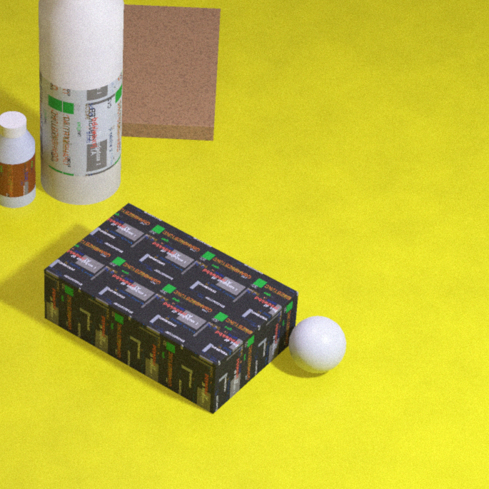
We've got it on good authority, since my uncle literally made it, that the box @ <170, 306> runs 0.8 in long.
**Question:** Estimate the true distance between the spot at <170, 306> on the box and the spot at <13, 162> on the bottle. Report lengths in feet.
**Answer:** 0.9 ft.

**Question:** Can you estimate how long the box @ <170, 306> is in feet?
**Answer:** I think there's been a mix-up: it looks like 0.8 ft, not 0.8 in.

